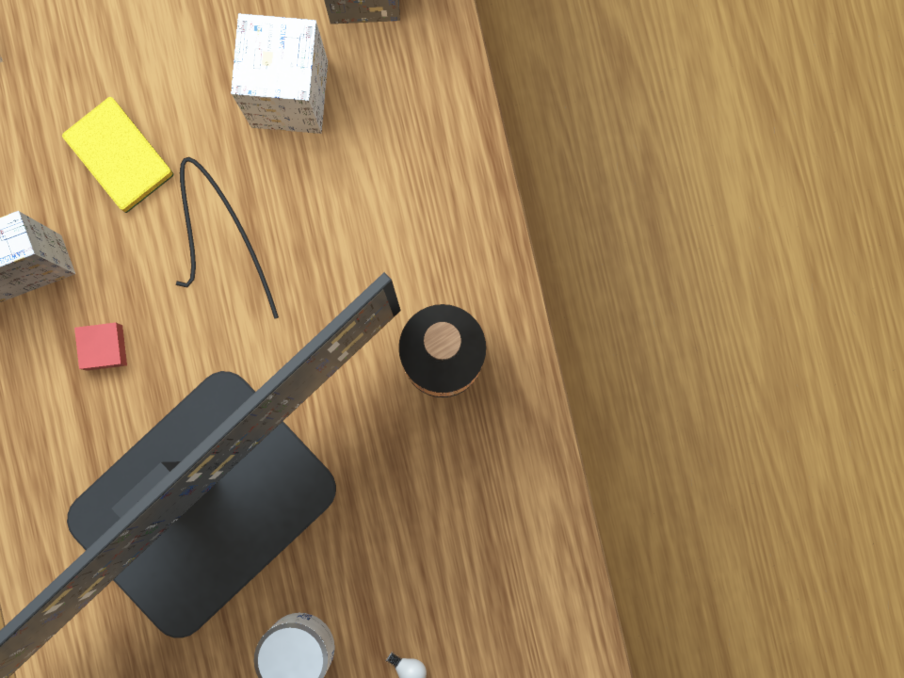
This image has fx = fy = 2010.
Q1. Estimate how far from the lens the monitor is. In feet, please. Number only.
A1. 6.3

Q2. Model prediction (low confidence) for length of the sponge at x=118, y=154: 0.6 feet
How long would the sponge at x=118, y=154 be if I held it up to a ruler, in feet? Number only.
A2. 0.3

